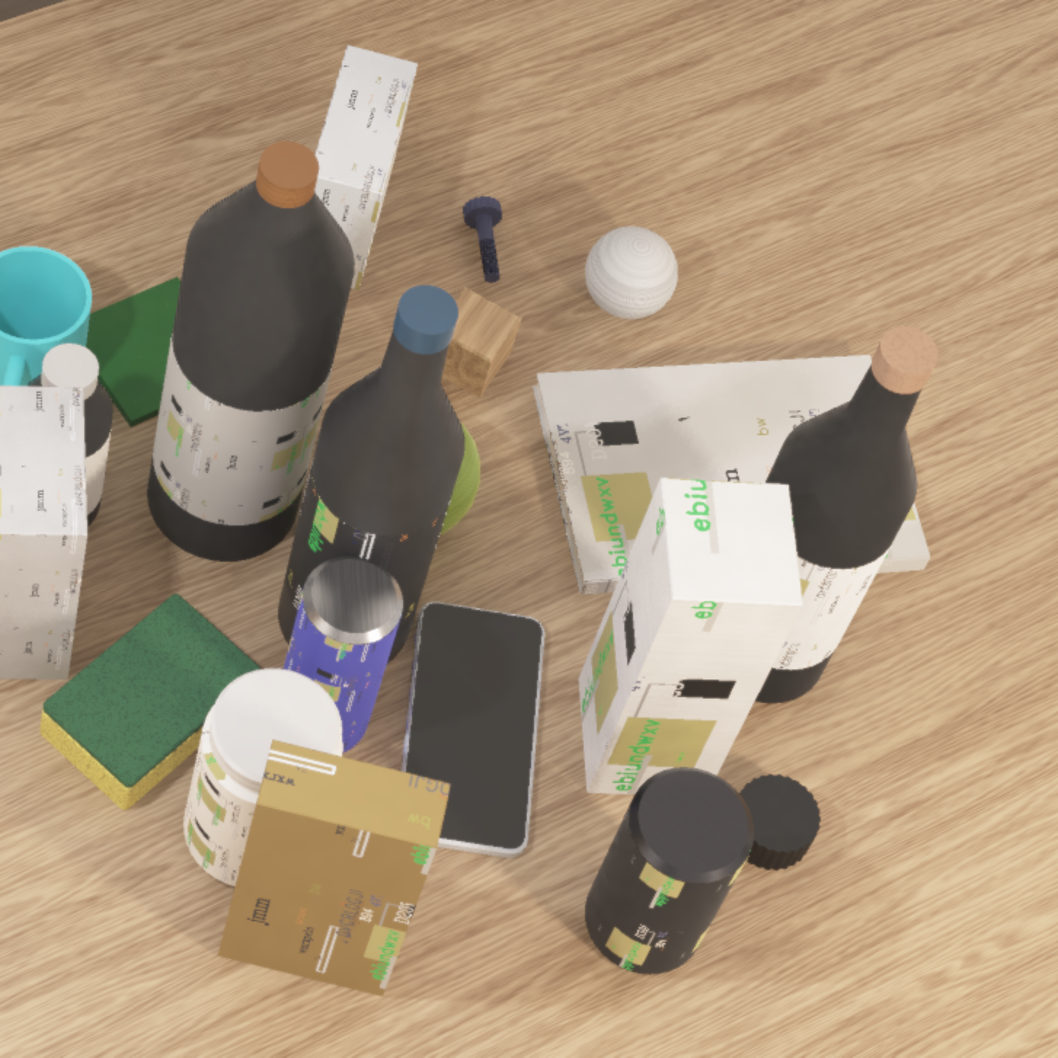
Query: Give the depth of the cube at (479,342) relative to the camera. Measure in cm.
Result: 187
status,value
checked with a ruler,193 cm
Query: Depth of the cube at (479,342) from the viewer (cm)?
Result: 193
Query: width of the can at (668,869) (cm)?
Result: 7
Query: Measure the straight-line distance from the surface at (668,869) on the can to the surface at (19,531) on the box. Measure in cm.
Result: 38
